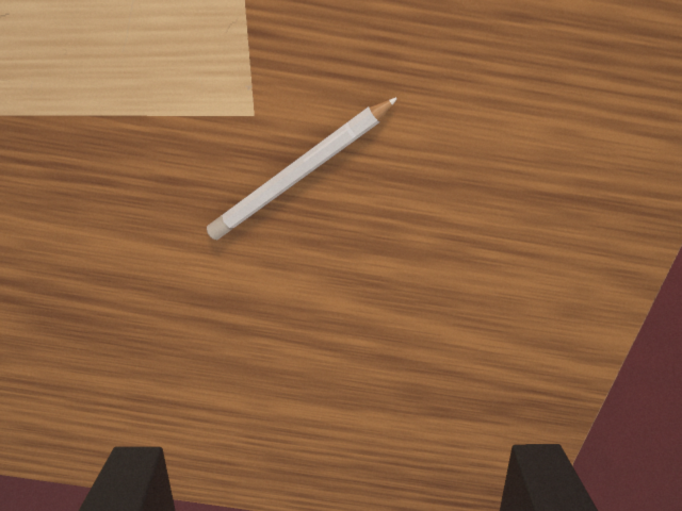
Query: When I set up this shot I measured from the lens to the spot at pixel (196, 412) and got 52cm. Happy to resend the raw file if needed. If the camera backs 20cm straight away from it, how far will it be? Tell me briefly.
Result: That comes to 72cm.
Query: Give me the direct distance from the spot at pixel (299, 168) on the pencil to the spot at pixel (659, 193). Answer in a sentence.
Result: The distance from the spot at pixel (299, 168) on the pencil to the spot at pixel (659, 193) is 24.5cm.
